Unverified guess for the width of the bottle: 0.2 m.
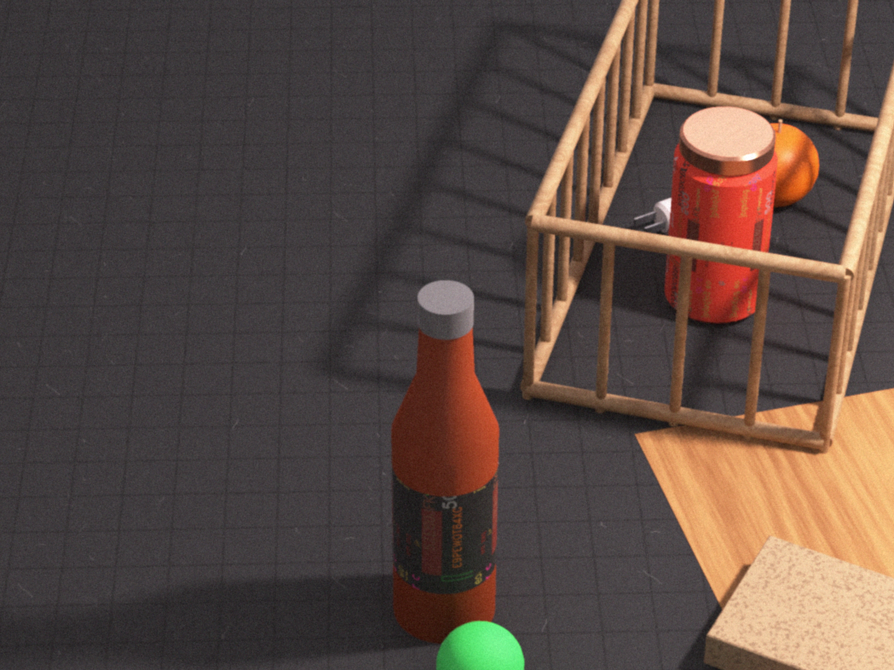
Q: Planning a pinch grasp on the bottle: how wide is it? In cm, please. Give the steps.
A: Distance from the camera ≈ 142.1 cm
Edges: (391, 462), (498, 462)
Apparent span = 498 − 391 = 107 px
Focal length ≈ 2560 px
Actual span = distance from the camera × apparent span ÷ focal length = 142.1 × 107 ÷ 2560 = 5.9 cm
